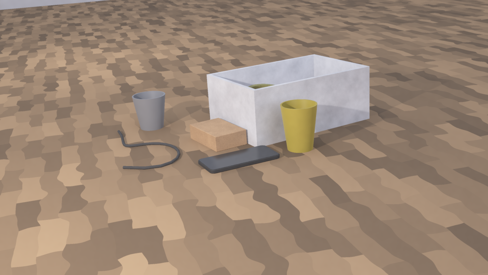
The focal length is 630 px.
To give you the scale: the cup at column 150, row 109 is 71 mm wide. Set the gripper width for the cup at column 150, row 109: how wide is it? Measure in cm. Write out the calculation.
Physical size ≈ 7.1 cm (as stated)
No estimate is needed, so the answer is 7.1 cm.
